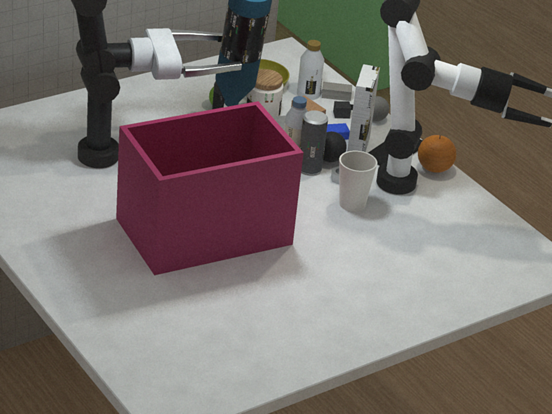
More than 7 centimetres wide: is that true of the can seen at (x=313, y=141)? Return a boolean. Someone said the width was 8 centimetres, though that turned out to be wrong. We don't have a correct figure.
false
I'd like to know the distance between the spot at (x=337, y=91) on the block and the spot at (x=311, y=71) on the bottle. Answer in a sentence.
Going straight from the spot at (x=337, y=91) on the block to the spot at (x=311, y=71) on the bottle covers 9 centimetres.
